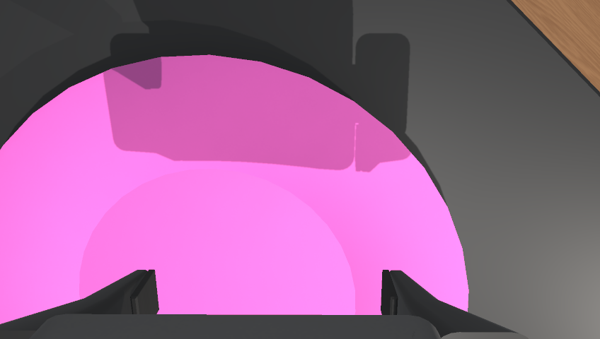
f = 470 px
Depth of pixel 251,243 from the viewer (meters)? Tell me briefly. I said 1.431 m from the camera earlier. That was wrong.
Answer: That's 0.222 m.
